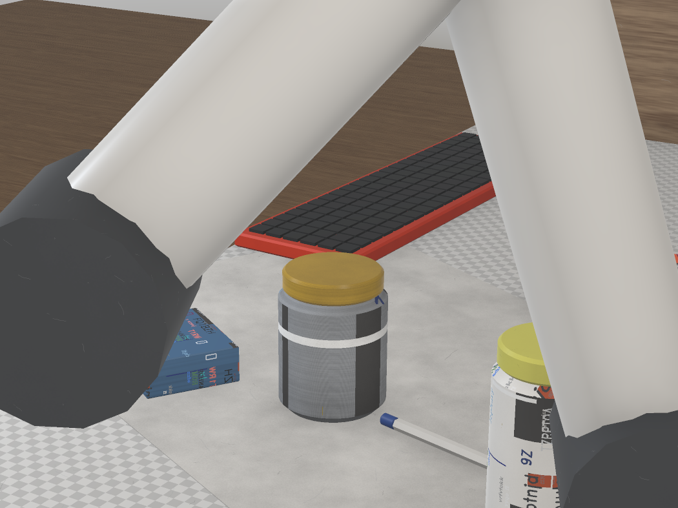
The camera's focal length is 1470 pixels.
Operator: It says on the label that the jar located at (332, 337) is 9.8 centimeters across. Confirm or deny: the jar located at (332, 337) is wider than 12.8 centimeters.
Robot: No
